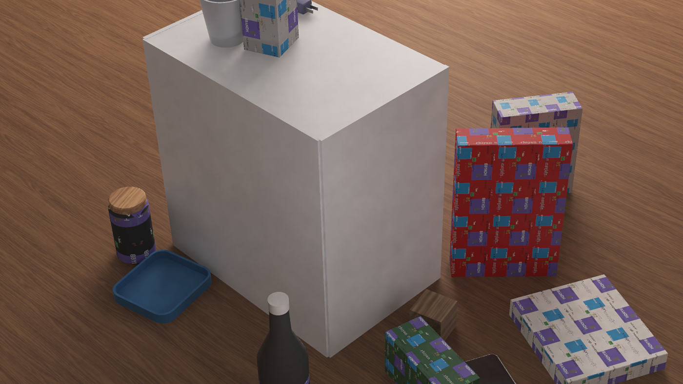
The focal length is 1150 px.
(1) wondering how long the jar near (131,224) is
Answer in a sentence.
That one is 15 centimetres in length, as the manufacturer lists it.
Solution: That's given as 15 centimetres.
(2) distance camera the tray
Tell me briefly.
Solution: 215 centimetres from the camera.
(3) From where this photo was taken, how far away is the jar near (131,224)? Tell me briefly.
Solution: 214 centimetres.
